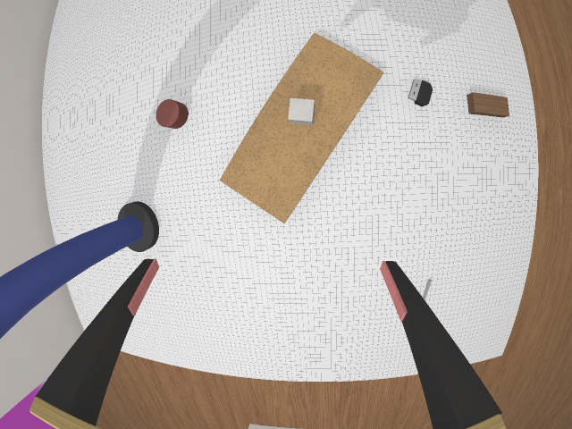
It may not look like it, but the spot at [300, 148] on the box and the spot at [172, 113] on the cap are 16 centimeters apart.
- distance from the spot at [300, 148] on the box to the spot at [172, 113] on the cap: 16 centimeters
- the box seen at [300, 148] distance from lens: 27 centimeters
